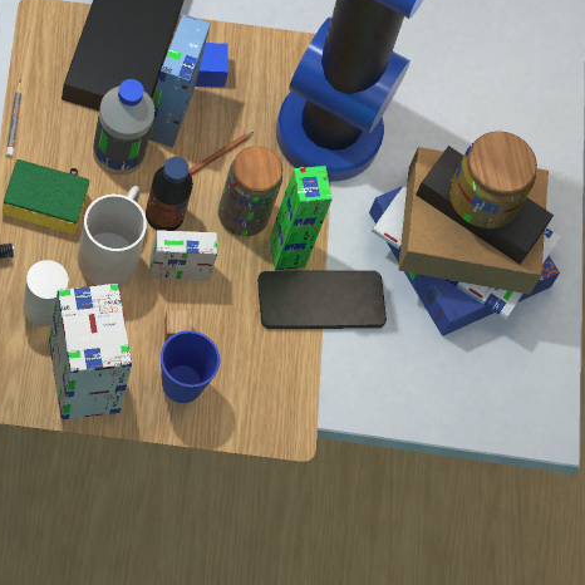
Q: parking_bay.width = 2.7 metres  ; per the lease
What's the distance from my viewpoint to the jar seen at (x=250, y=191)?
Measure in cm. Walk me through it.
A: True size ≈ 6.4 cm
Opposite edges: (226, 183), (276, 199)
Apparent size = √((276 − 226)² + (199 − 183)²) = 52 px
Focal length ≈ 2290 px
Depth = focal length × true size ÷ apparent size = 2290 × 6.4 ÷ 52 = 281.8 cm
